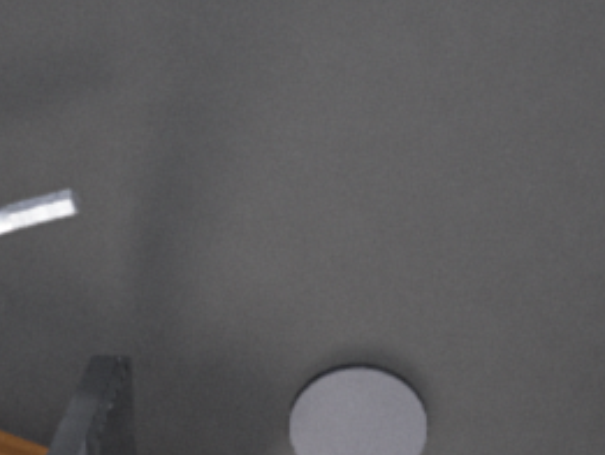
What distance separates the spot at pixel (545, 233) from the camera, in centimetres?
17.5 cm

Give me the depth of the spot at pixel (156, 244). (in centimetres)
18 cm

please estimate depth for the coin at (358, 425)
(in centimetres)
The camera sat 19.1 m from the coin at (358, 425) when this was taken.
That 19.1 m doesn't fit this picture. I'd estimate 19.1 cm.

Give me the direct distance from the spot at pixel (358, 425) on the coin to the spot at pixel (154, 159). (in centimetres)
5.9 cm

